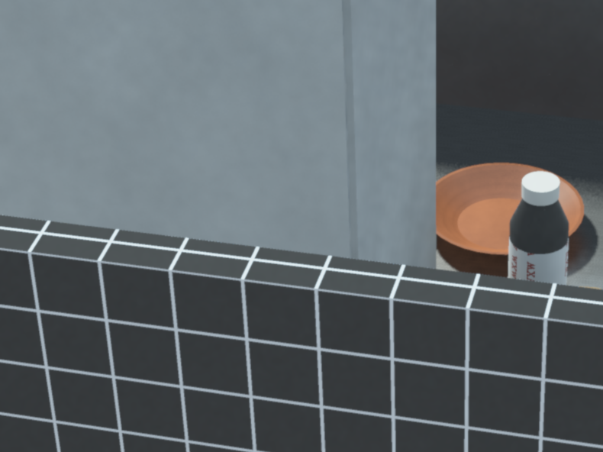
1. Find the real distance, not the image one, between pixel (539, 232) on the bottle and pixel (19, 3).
0.5 m
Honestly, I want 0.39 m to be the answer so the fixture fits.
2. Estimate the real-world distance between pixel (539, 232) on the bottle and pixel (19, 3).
0.5 m
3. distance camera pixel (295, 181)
1.27 m
